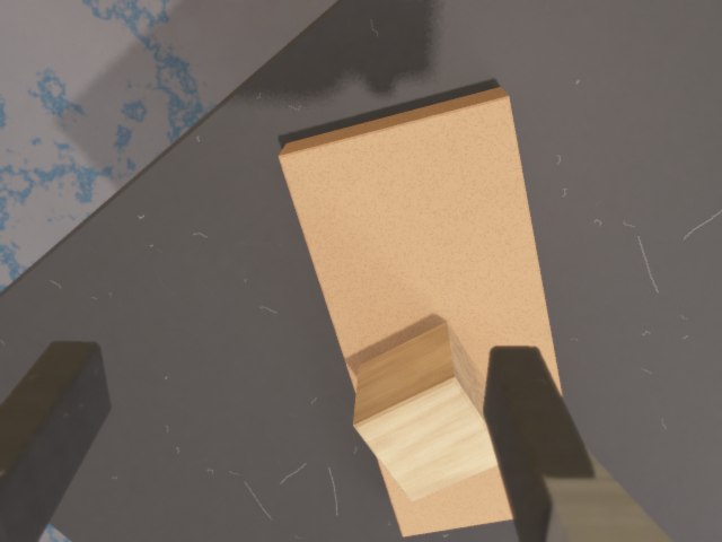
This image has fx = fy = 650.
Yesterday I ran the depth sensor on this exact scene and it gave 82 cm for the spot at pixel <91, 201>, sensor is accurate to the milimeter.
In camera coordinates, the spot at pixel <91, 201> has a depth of 82 cm.
